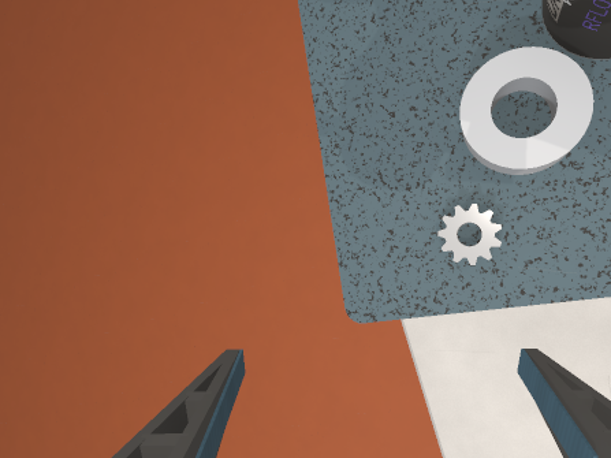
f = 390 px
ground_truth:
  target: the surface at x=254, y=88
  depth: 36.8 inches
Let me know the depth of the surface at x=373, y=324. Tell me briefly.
The camera is separated from the surface at x=373, y=324 by 31.1 inches.
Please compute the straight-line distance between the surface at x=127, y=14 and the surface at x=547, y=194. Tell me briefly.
The 3D distance between the surface at x=127, y=14 and the surface at x=547, y=194 comes to 49.4 inches.
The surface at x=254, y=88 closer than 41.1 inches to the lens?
Yep.
